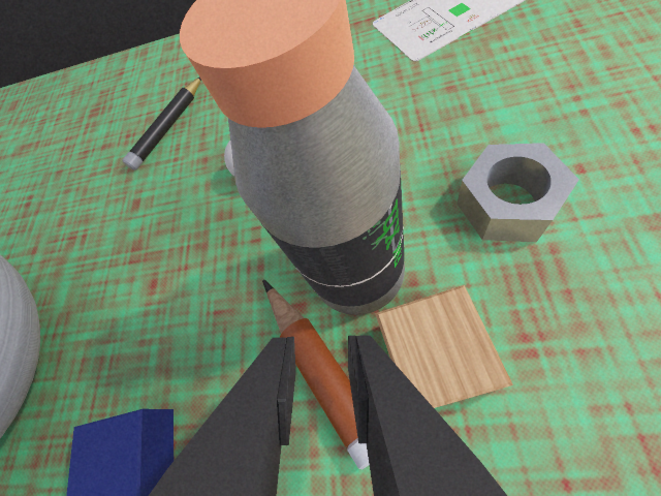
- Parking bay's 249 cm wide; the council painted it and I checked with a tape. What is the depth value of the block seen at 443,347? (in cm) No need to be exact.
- Around 13 cm.
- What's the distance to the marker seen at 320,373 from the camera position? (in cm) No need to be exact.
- I'd estimate 14 cm.
